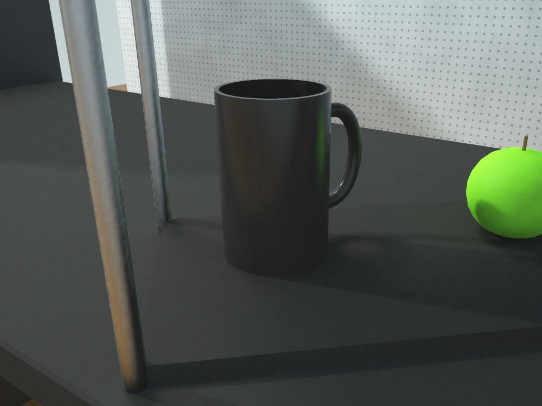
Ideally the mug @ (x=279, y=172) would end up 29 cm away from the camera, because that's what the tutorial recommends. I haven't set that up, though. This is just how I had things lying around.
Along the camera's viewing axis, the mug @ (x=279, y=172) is 30 cm out.
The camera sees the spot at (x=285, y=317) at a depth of 28 cm.
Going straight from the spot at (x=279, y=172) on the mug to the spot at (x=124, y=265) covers 11 cm.
